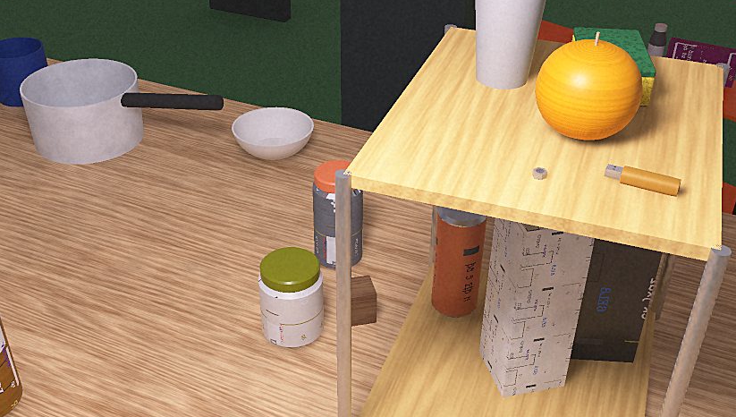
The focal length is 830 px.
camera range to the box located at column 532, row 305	0.78 m.
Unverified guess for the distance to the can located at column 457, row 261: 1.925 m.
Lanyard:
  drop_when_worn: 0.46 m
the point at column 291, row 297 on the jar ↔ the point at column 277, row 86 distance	2.695 m.
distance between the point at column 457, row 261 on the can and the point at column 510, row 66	0.249 m.
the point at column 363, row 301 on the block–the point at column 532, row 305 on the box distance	0.219 m.
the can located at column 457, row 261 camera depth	0.895 m.
